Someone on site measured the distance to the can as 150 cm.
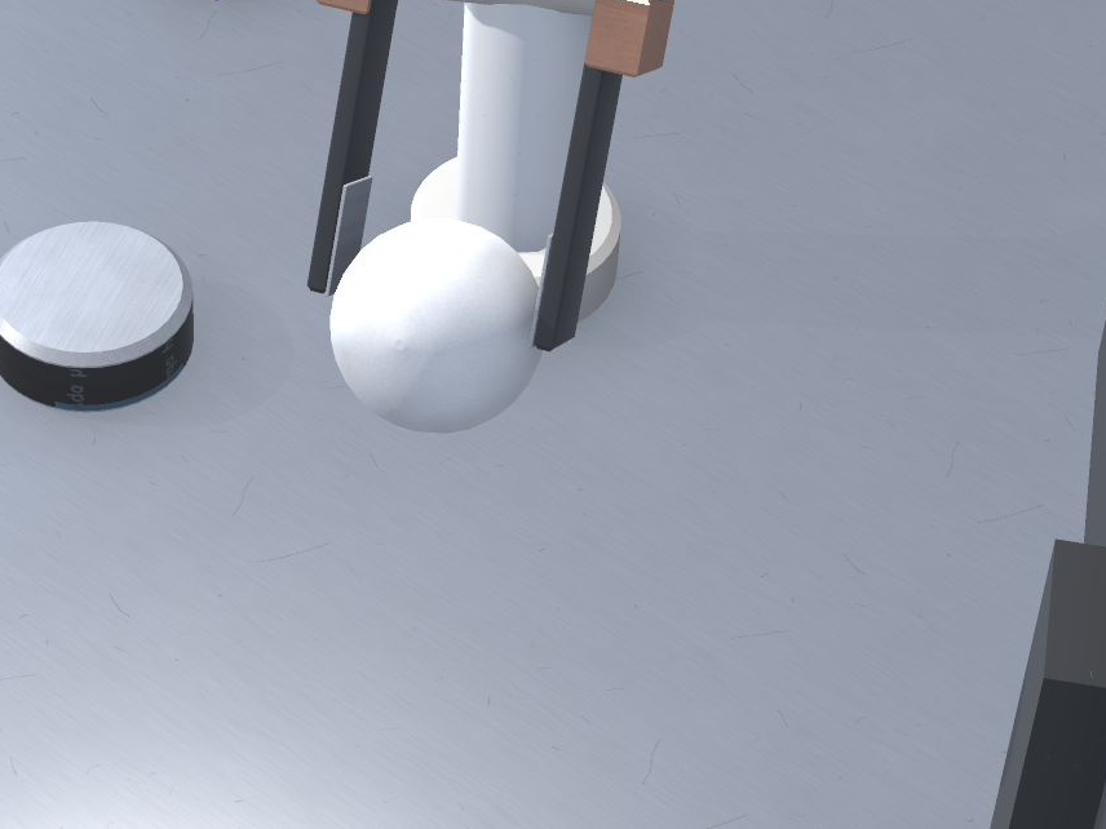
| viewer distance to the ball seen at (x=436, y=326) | 110.4 cm |
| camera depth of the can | 150 cm |
